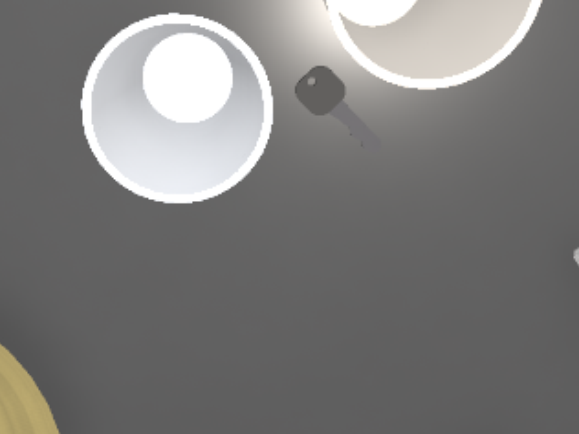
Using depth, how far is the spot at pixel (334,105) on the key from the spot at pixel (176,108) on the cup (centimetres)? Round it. I'd say 7 cm.
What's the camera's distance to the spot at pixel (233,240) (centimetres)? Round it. Close to 38 cm.
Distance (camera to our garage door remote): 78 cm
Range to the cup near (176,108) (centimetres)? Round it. I'd say 35 cm.
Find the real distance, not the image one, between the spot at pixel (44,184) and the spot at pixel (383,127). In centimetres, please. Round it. Around 16 cm, point to point.
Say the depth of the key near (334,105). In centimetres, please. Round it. It's roughly 36 cm from the lens.
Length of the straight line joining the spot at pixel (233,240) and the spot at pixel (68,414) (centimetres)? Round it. The distance is about 13 cm.
